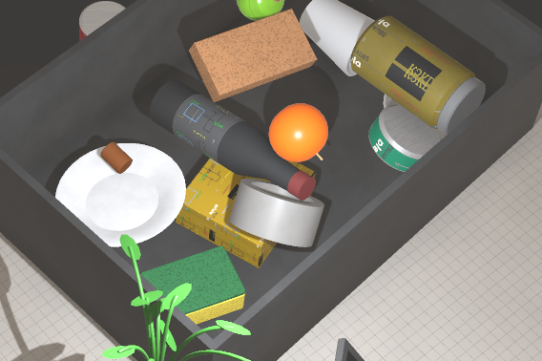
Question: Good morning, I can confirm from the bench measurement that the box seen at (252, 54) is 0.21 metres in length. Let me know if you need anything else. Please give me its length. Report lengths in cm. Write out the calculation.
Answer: Real size ≈ 21.0 cm (as stated)
There's nothing to calculate: the length is 21.0 cm.
